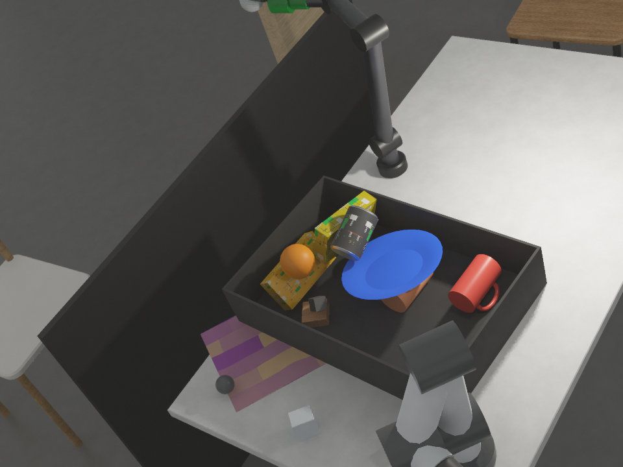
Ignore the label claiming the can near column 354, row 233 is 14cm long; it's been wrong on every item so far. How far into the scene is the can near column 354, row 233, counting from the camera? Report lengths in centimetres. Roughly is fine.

approx. 209cm

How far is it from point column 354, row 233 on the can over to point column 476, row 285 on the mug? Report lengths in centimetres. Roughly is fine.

approx. 30cm

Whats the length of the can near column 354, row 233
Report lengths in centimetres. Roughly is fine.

approx. 12cm

